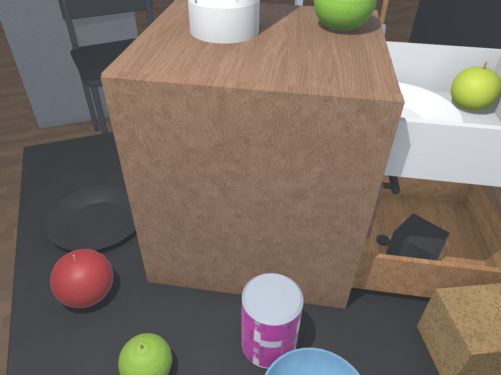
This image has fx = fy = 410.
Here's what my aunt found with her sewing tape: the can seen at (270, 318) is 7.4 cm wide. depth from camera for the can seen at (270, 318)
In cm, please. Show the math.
Actual size ≈ 7.4 cm (given)
Edge pixels: (241, 320), (300, 321)
Size in pixels = √((300 − 241)² + (321 − 320)²) = 59 px
Distance from the camera = focal length × actual size ÷ size in pixels = 410 × 7.4 ÷ 59 = 51.4 cm
